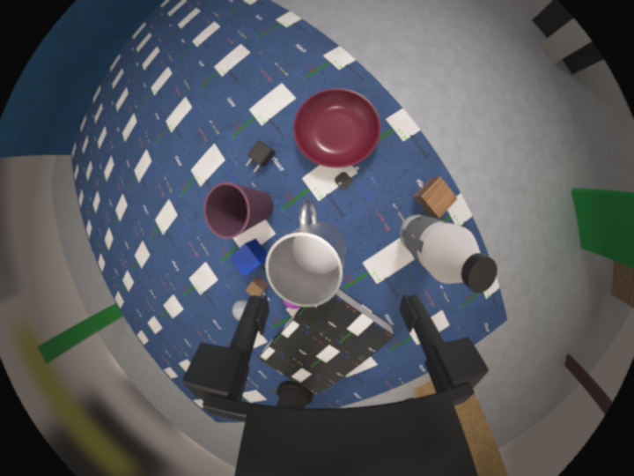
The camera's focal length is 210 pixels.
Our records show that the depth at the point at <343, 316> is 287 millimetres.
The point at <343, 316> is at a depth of 287 millimetres.
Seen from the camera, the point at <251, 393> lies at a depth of 405 millimetres.
